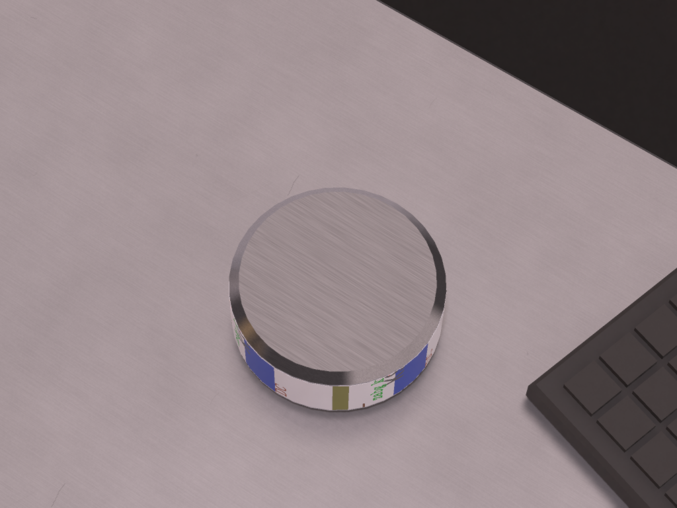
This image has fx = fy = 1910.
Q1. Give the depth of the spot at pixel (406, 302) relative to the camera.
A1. 73.7cm.

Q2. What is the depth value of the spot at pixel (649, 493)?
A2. 72.7cm.

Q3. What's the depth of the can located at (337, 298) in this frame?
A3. 73.8cm.

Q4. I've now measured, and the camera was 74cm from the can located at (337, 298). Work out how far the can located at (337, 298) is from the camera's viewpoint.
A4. 74cm.

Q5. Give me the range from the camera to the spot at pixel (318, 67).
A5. 82.6cm.

